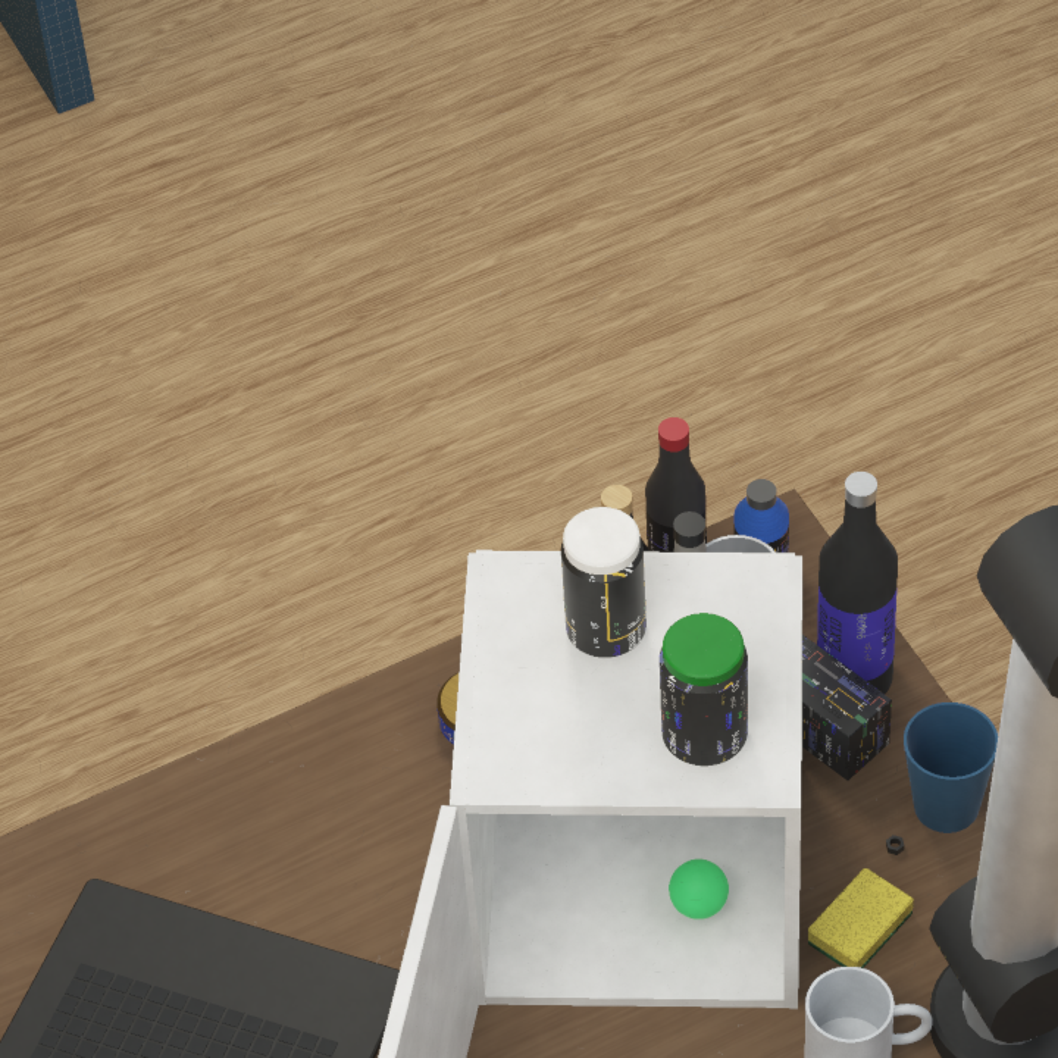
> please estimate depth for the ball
Approximately 3.55 metres.
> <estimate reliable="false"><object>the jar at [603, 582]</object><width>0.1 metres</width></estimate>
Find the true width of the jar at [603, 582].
Approximately 0.07 metres.
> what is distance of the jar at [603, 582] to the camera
Approximately 3.3 metres.
